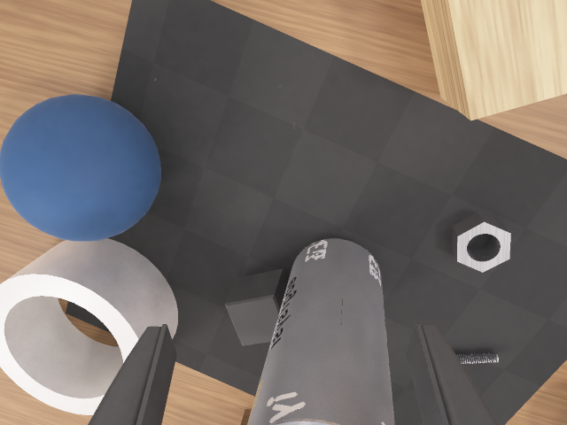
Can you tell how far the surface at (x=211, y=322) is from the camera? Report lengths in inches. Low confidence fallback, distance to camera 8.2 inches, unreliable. 11.2 inches
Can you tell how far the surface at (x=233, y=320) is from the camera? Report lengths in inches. 9.6 inches
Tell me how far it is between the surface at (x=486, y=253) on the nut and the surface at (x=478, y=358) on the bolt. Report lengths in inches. 2.8 inches
